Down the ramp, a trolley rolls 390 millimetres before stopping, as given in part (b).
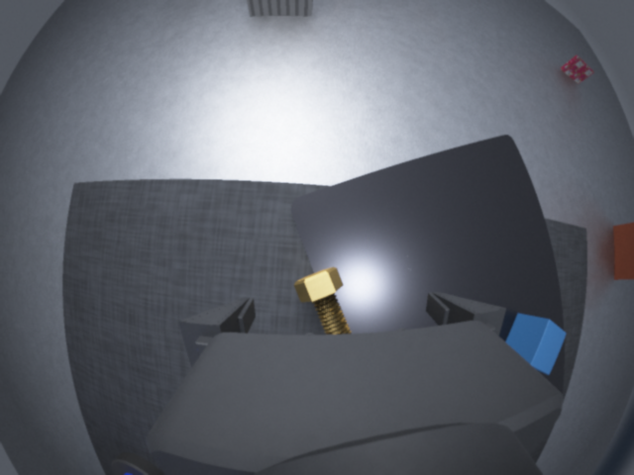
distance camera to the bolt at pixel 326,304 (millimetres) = 183
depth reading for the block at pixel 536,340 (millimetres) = 167
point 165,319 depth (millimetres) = 198
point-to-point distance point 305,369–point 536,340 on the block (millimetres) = 255
